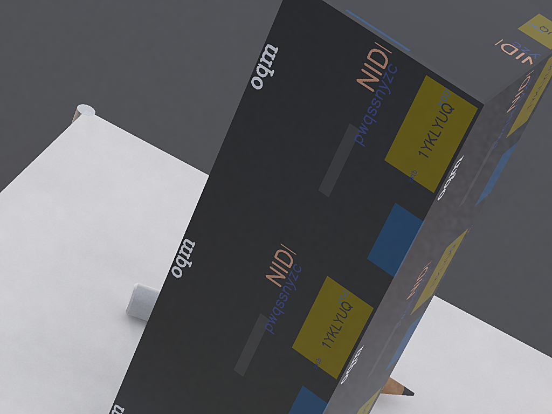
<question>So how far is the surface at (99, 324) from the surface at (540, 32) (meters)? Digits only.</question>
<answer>0.237</answer>
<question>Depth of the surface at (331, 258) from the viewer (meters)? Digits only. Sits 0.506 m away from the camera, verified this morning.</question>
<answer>0.506</answer>
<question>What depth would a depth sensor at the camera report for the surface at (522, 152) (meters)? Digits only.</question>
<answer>3.859</answer>
